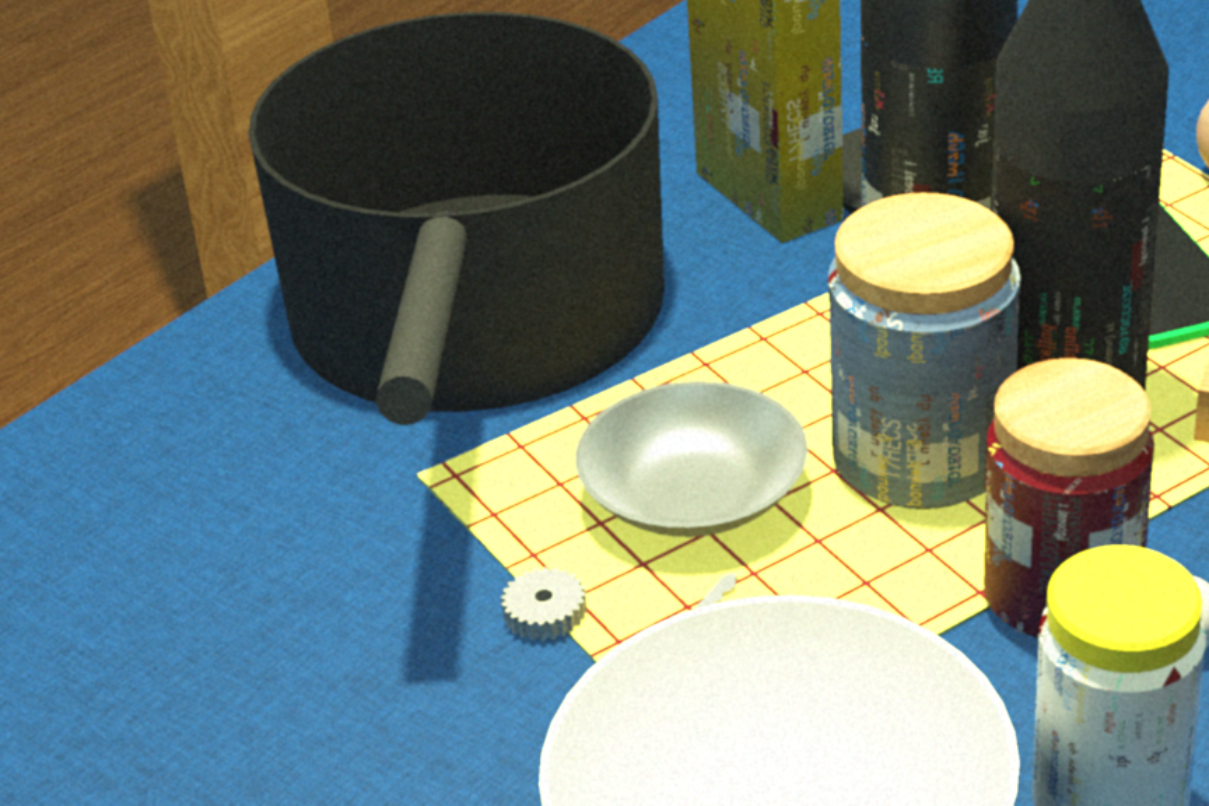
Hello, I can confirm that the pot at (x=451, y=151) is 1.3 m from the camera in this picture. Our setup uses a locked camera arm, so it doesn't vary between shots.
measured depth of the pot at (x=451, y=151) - 1.3 m.
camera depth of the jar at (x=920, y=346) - 1.028 m.
